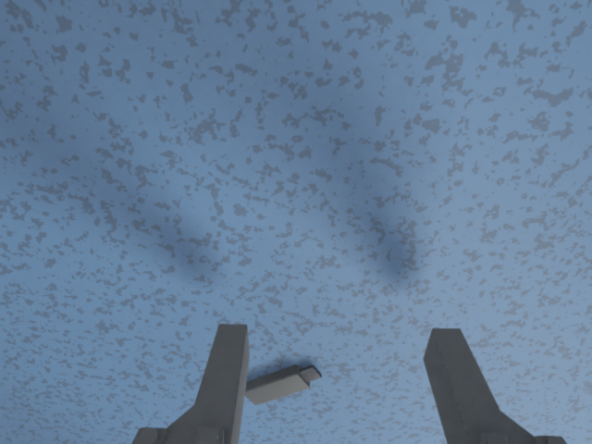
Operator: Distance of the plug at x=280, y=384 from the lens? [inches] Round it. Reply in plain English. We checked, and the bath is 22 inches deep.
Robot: The depth at the plug at x=280, y=384 is 7 inches.
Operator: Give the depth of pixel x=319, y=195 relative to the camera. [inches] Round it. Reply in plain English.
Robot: The depth at pixel x=319, y=195 is 5 inches.
